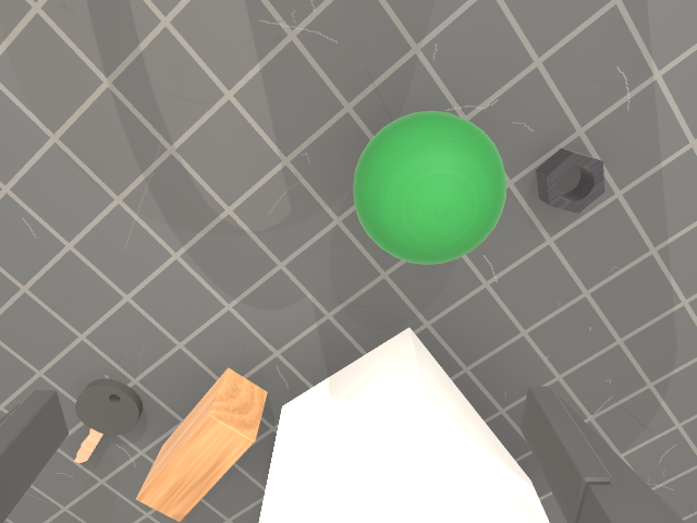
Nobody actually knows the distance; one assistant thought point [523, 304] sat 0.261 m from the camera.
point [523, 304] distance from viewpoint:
0.159 m
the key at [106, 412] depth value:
0.172 m
